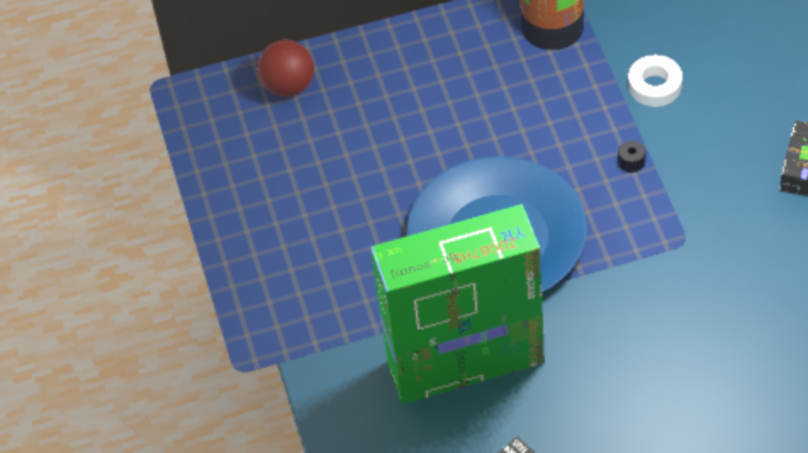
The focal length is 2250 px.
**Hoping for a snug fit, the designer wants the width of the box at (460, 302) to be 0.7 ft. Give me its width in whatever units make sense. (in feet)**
Just about 0.6 ft.

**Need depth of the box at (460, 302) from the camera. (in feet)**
Its depth is about 7.6 ft.

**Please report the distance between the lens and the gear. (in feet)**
Roughly 8.5 ft.

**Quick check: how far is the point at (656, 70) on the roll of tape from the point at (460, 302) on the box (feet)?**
That's roughly 1.7 ft.

